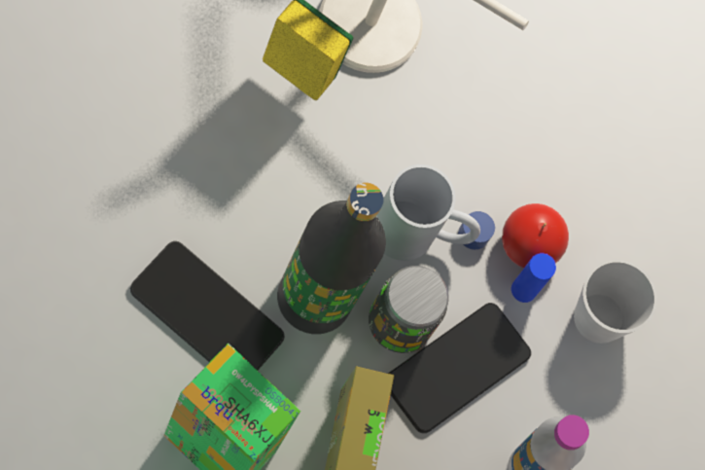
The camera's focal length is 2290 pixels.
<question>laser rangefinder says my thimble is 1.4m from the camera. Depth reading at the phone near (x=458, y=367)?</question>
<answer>2.26m</answer>
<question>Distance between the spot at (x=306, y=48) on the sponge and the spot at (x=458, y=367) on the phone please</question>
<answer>0.35m</answer>
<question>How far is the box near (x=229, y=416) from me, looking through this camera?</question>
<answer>2.04m</answer>
